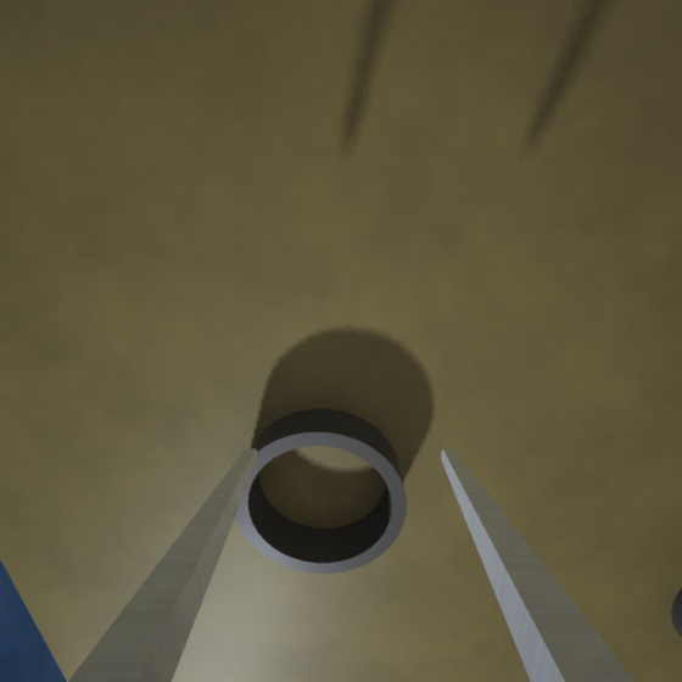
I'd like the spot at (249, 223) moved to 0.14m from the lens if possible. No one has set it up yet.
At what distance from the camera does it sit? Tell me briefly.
Looks like 0.163m.
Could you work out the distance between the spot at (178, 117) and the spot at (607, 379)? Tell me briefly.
~0.245m
